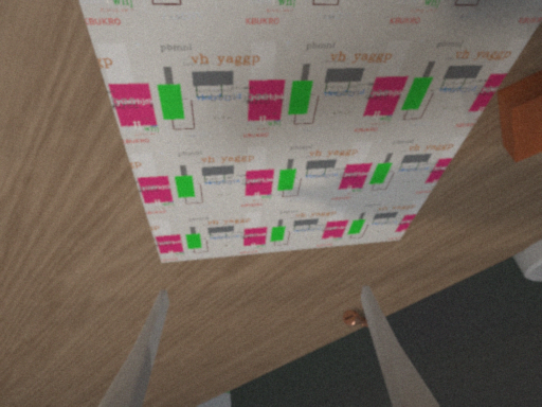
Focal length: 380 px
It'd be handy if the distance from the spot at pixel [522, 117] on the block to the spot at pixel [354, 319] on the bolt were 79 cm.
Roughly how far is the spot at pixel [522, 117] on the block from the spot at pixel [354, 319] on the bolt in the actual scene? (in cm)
About 31 cm
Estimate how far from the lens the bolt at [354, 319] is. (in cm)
About 46 cm
